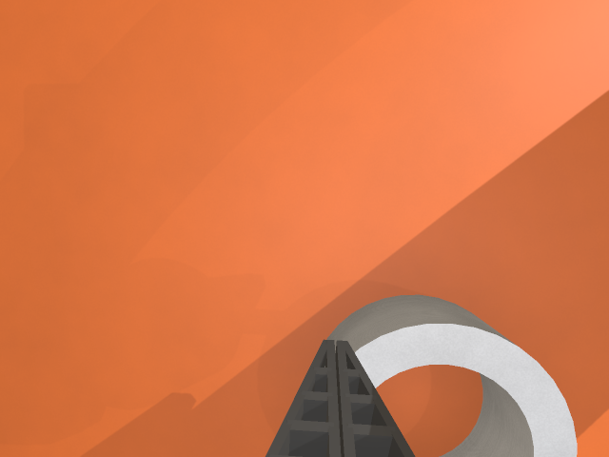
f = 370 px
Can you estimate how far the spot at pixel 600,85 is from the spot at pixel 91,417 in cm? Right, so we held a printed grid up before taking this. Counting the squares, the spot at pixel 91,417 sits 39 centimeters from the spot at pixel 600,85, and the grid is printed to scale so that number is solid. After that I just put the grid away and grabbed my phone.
39
